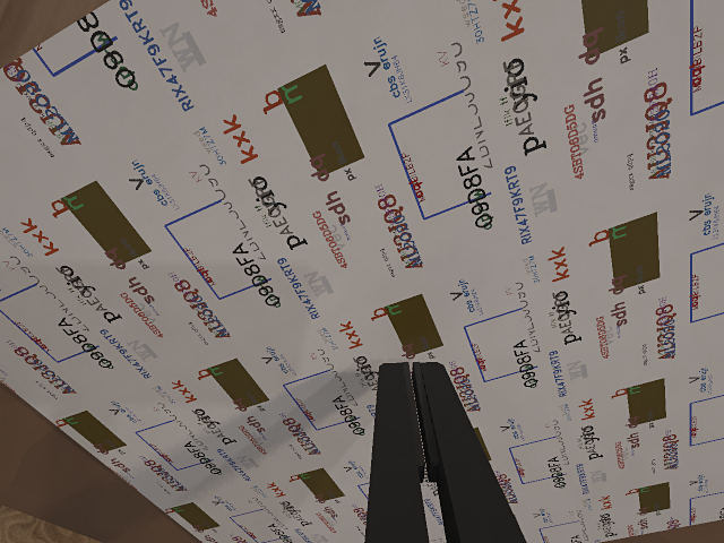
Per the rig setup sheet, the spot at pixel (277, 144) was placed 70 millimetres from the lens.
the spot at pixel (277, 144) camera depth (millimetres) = 70
